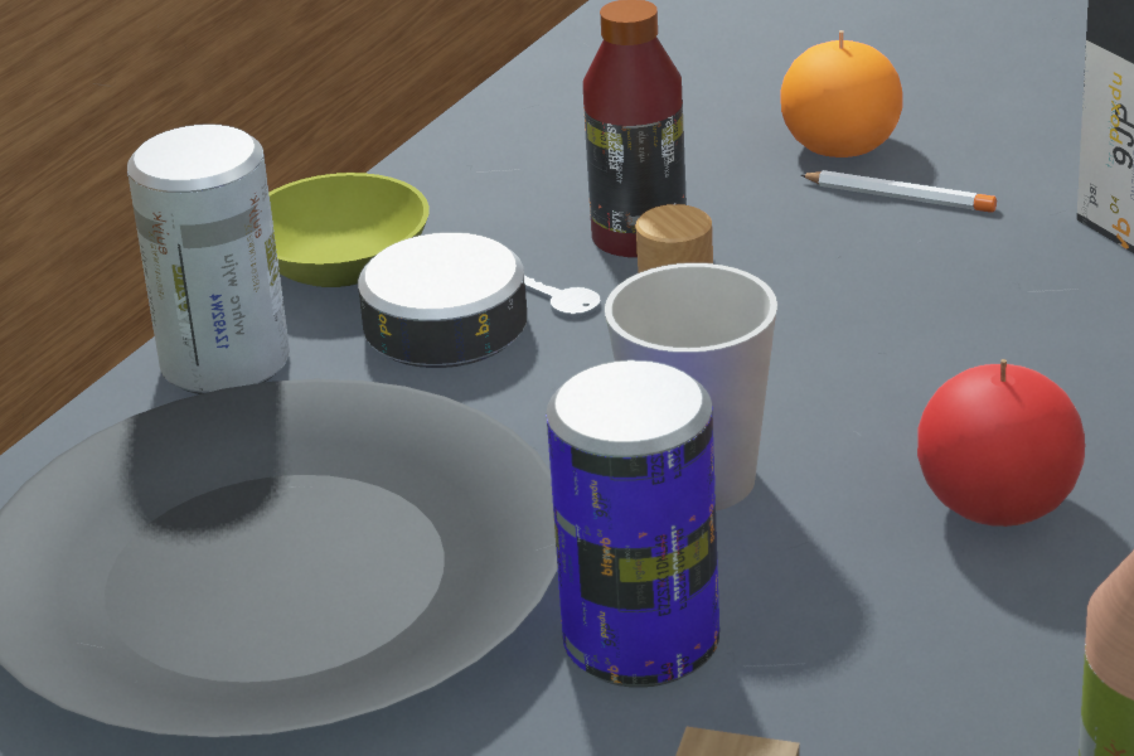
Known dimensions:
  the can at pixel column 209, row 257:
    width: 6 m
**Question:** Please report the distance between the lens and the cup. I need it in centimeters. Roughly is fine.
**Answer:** 106 cm

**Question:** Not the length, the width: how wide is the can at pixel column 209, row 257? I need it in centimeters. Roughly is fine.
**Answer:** Roughly 6 cm. The 6 m figure must have the wrong number or unit.

